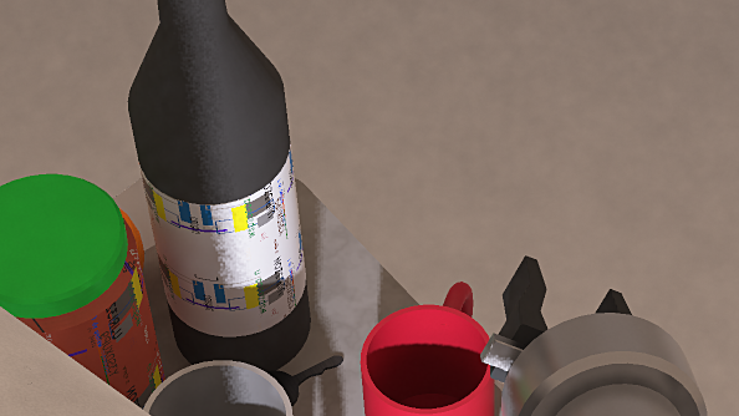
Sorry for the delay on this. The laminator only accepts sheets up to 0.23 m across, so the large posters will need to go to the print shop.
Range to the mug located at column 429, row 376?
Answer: 1.145 m.
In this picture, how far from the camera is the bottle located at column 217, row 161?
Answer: 1.034 m.
